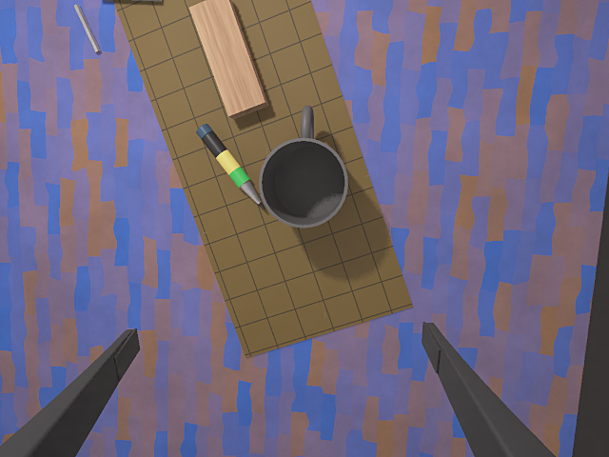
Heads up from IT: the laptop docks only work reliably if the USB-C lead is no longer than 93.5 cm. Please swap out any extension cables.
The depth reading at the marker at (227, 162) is 48 cm.
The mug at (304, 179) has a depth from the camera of 48.7 cm.
